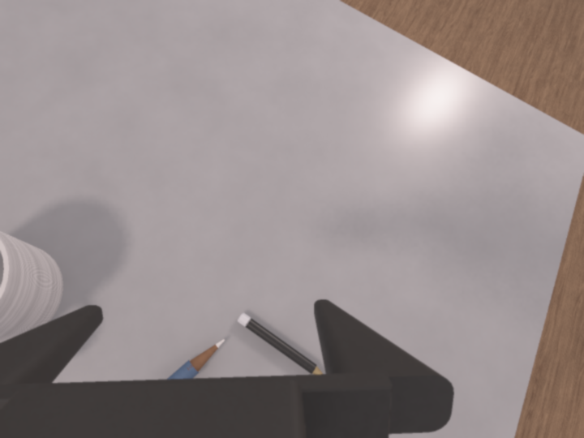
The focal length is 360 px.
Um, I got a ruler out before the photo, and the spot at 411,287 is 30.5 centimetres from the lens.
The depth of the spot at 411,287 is 30.5 centimetres.
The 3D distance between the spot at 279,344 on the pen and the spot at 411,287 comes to 12.1 centimetres.
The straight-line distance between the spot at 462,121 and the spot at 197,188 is 26.9 centimetres.
